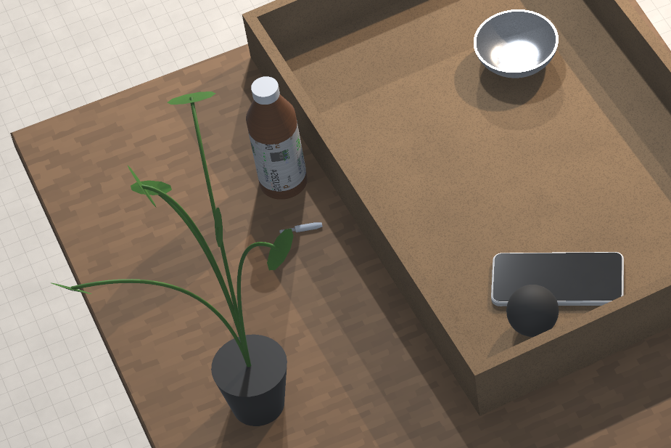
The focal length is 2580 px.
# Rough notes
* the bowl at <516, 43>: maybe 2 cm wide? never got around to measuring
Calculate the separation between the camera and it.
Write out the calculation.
Actual span ≈ 9.9 cm
Edges: (474, 43), (557, 43)
Apparent span = 557 − 474 = 83 px
Depth = focal length × actual span / apparent span = 2580 × 9.9 / 83 = 307.7 cm
